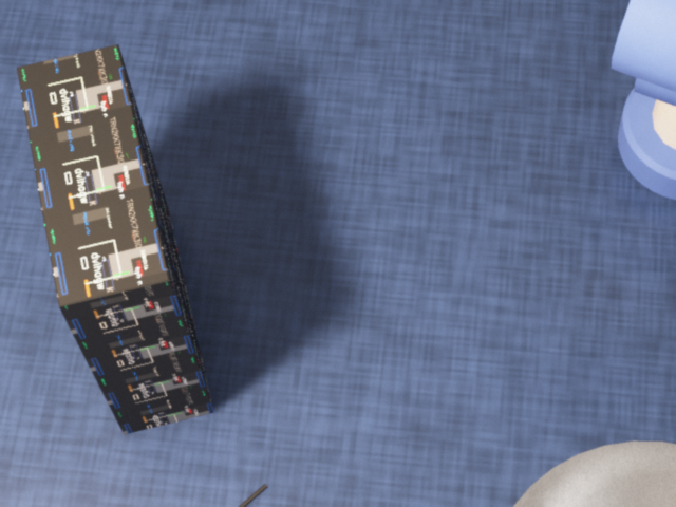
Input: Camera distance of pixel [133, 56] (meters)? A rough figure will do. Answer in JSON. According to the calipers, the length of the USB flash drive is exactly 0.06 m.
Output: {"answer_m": 1.14}
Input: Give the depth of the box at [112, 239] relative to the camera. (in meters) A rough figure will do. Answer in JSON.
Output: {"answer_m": 0.83}
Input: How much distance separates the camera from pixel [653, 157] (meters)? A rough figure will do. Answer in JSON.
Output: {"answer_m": 1.04}
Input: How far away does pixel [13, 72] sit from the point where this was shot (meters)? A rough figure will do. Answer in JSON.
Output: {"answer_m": 1.14}
